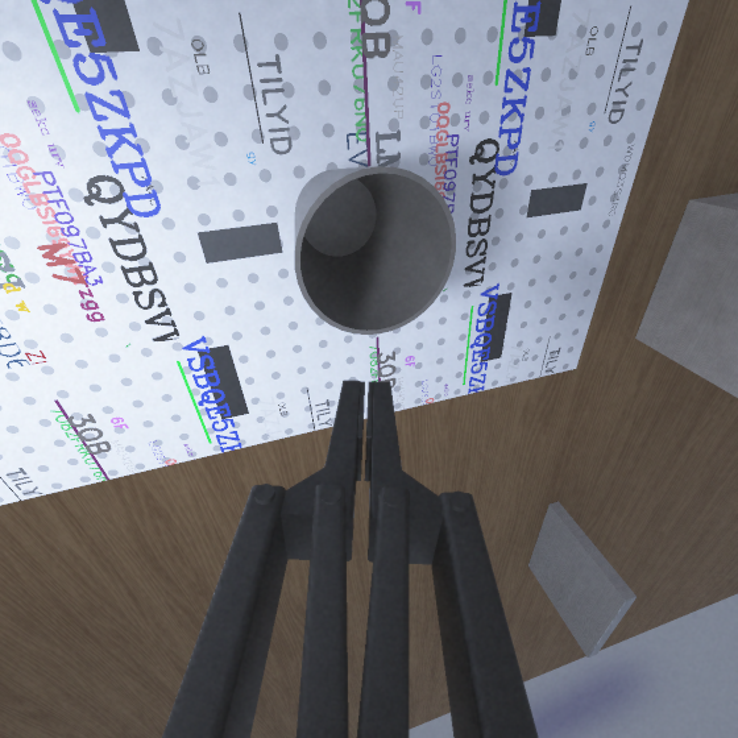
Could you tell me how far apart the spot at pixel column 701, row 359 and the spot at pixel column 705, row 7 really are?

Approximately 35.3 inches

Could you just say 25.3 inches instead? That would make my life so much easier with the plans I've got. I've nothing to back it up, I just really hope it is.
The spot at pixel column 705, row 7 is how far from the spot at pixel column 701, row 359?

Approximately 35.3 inches

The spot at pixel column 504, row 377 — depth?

Approximately 17.4 inches

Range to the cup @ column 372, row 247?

Approximately 11.8 inches

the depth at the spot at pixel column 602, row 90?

Approximately 11.8 inches

